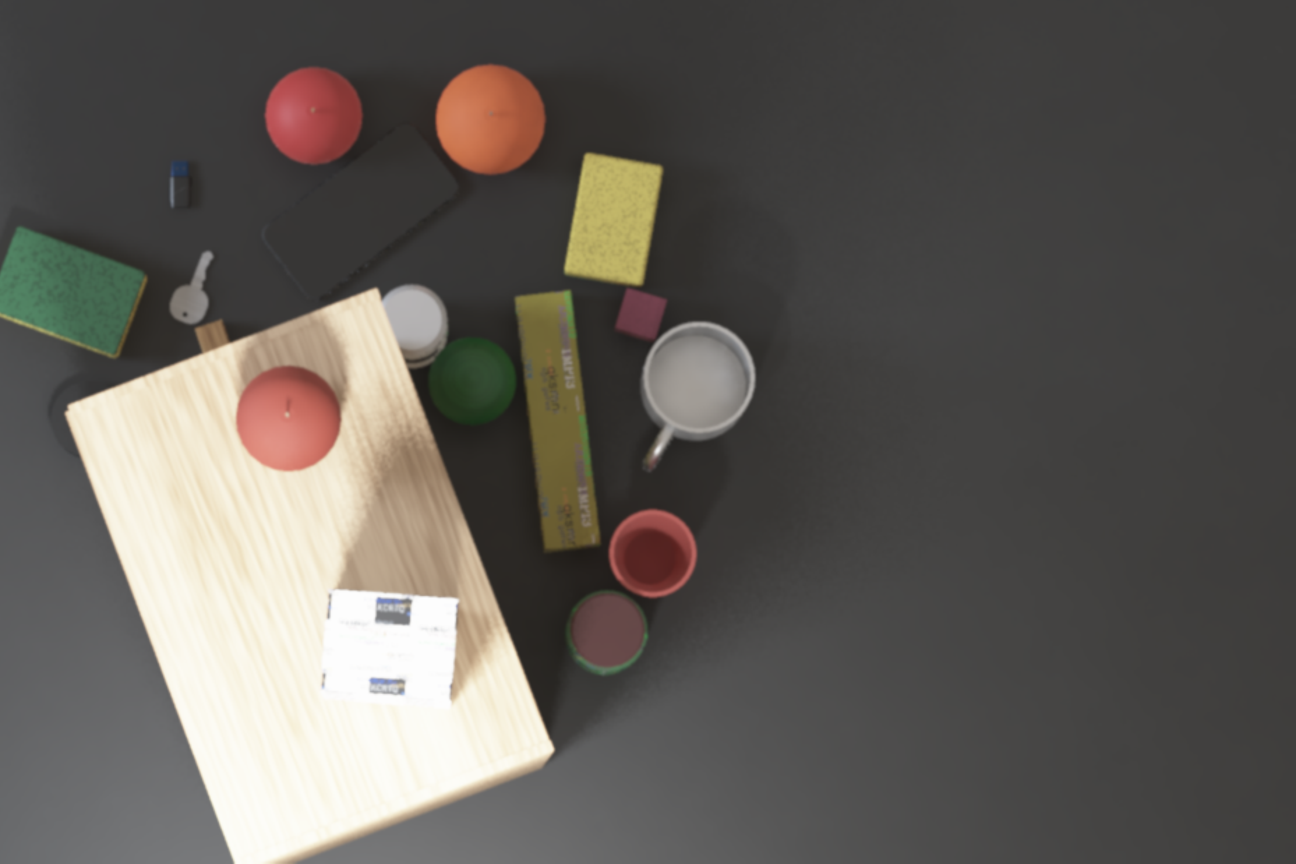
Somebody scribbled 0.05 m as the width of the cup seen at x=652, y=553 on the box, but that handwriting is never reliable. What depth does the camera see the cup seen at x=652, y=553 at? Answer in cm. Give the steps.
Actual span: about 6.8 cm
Endpoints: (610, 553), (695, 553)
Span in the image = 695 - 610 = 85 px
Focal length: about 7470 px
Depth = focal length * actual span / span in the image = 7470 * 6.8 / 85 = 597.6 cm
